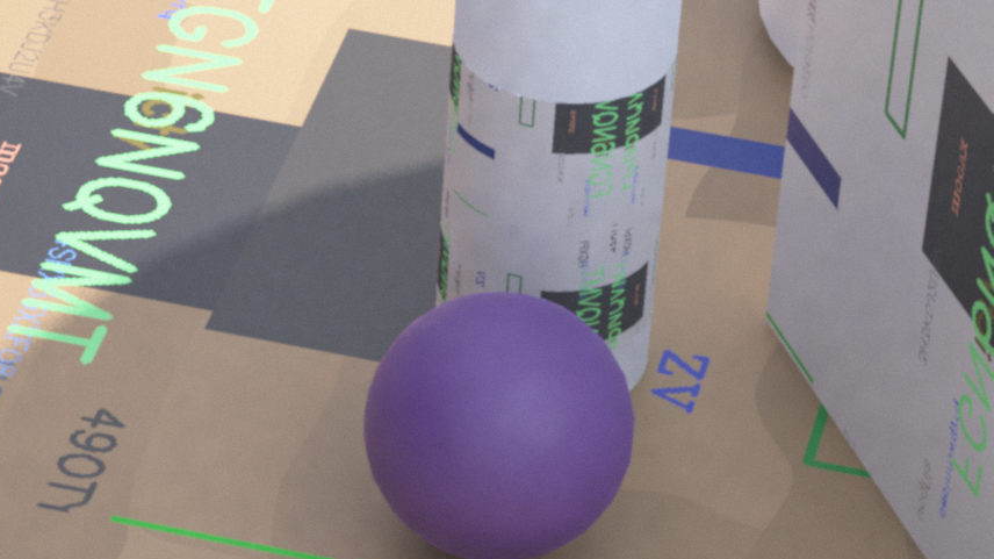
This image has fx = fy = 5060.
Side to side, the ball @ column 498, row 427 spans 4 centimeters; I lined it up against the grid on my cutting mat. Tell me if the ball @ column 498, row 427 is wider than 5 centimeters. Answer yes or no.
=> No.
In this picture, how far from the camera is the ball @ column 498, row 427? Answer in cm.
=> Approximately 74 centimeters.
